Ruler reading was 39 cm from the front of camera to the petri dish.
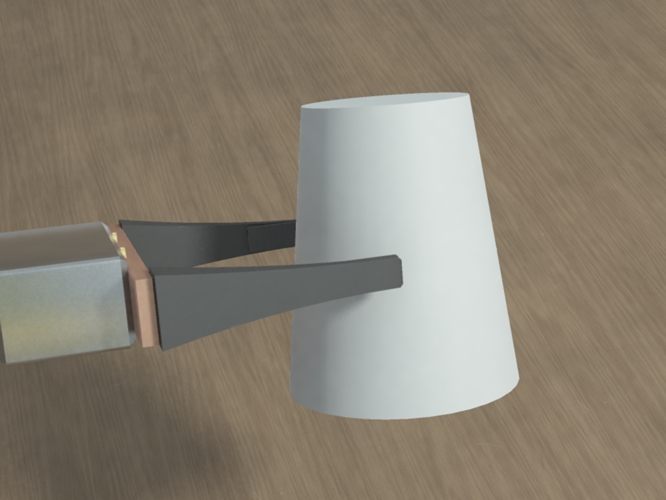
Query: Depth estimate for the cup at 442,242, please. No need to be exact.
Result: 38 cm
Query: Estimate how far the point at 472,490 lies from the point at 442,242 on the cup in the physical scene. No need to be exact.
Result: 24 cm
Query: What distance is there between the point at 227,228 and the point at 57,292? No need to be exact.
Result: 11 cm
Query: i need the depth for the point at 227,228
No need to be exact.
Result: 44 cm
